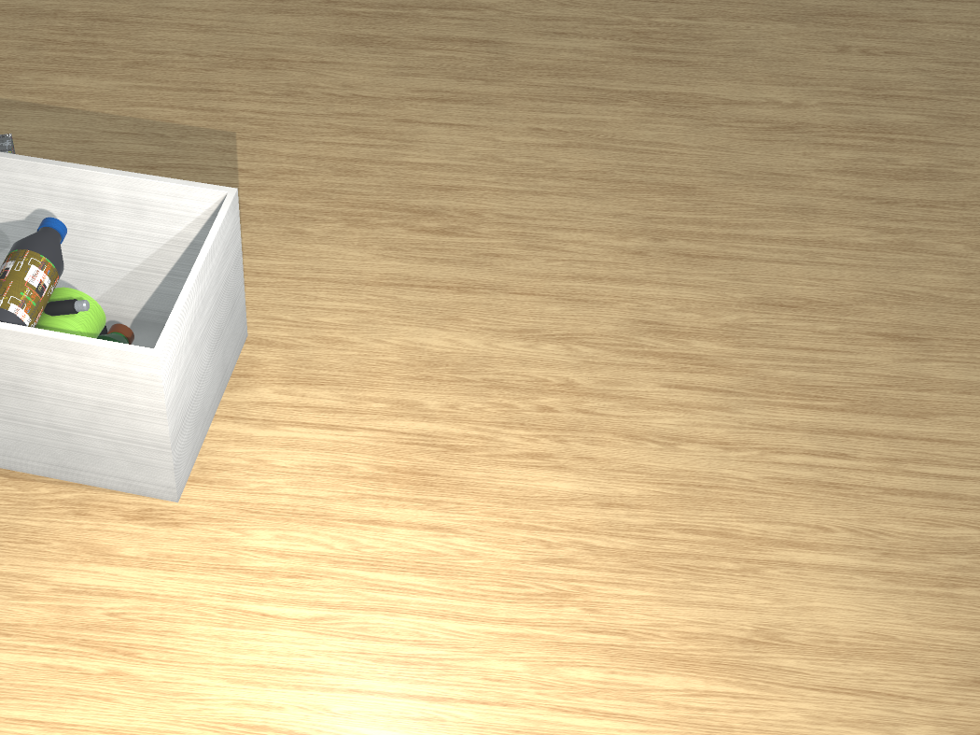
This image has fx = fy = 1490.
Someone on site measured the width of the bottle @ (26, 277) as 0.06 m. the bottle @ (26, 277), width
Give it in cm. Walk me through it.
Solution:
Actual size: about 6.0 cm (from the question)
Answer: 6.0 cm
